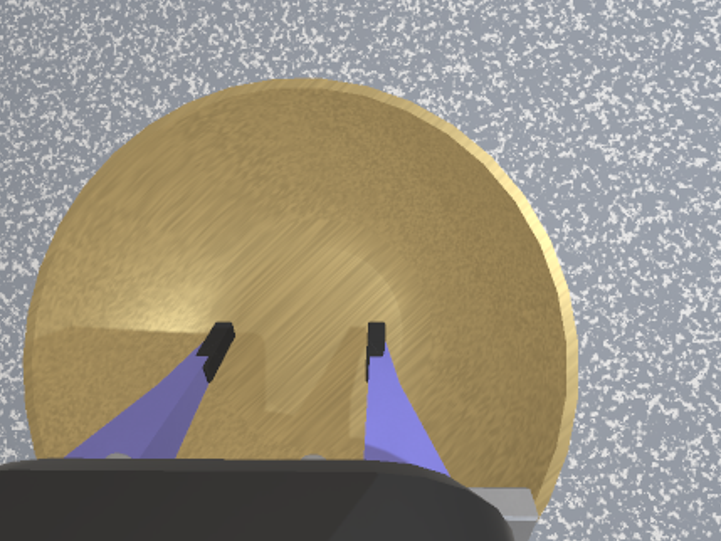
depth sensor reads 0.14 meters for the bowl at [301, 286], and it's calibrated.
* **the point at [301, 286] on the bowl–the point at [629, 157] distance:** 0.133 meters
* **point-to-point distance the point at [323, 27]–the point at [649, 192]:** 0.143 meters
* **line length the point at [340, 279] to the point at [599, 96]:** 0.121 meters
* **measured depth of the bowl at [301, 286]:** 0.14 meters
